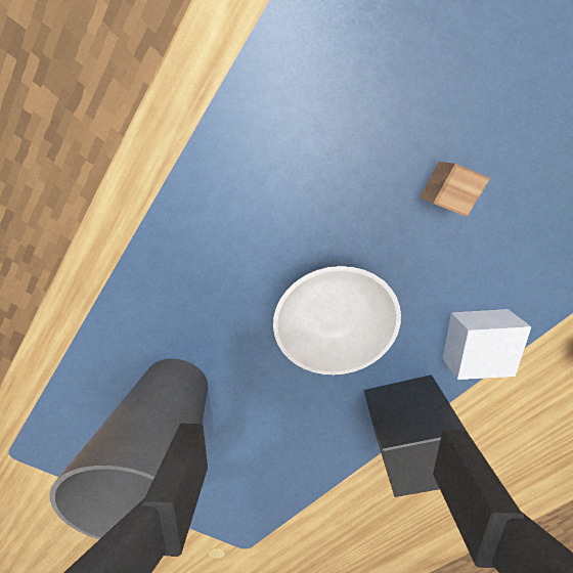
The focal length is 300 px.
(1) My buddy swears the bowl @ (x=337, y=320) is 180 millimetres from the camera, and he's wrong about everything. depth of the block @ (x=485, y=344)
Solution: ~221 millimetres
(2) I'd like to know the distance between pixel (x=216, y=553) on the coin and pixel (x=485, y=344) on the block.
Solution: ~419 millimetres
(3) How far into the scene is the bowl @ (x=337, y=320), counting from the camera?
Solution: ~238 millimetres
